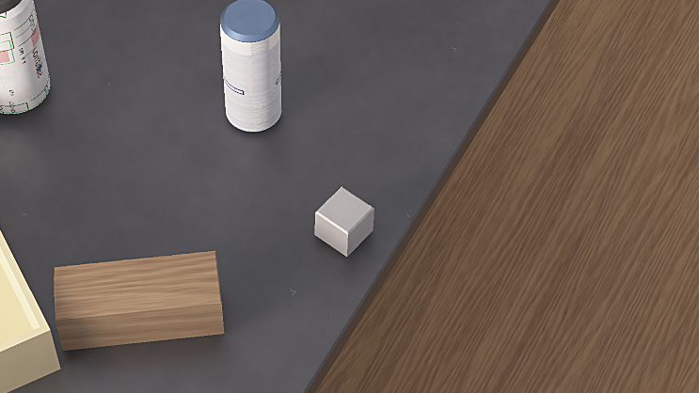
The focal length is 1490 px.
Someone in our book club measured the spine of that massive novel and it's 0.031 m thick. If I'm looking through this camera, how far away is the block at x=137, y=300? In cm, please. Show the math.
Real size ≈ 13.7 cm
Endpoints: (55, 309), (219, 292)
Apparent size = √((219 − 55)² + (309 − 292)²) = 165 px
Distance = focal length × real size ÷ apparent size = 1490 × 13.7 ÷ 165 = 123.7 cm
